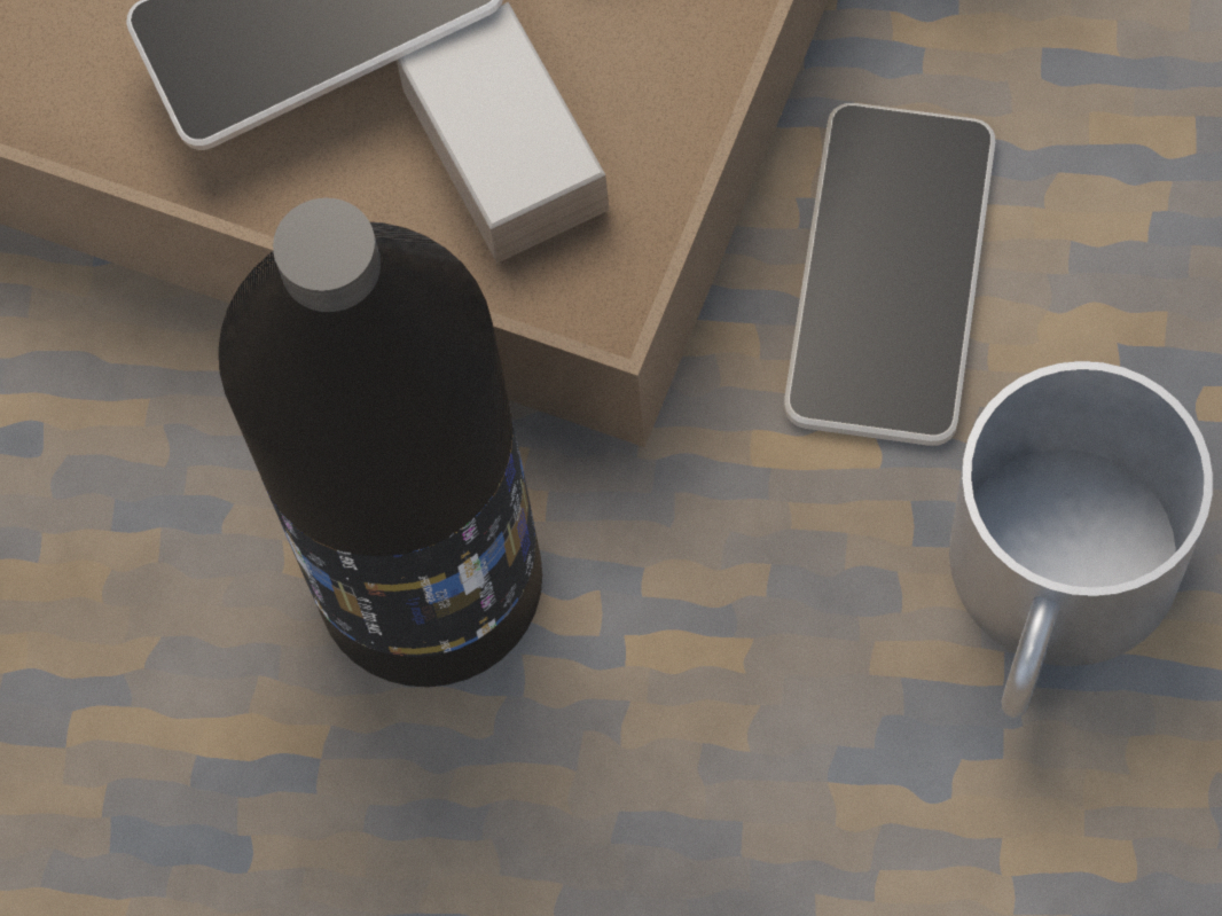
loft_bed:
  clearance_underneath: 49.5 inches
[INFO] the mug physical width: 4.3 inches
